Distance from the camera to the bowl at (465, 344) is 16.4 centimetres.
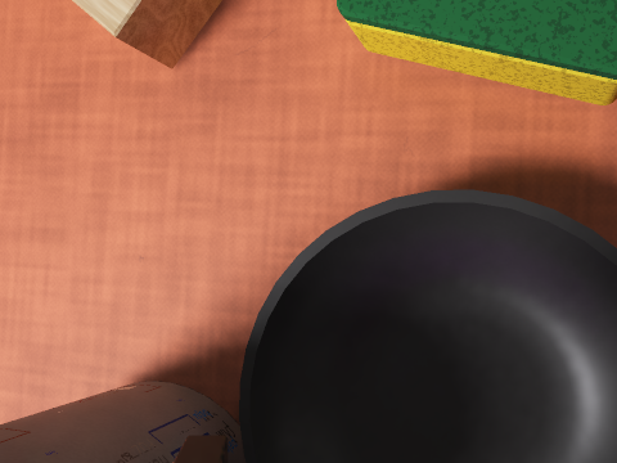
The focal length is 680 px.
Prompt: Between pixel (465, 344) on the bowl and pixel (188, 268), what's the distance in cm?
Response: Straight-line distance, pixel (465, 344) on the bowl to pixel (188, 268): 7.8 centimetres.

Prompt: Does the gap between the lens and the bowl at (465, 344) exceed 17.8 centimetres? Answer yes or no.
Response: no

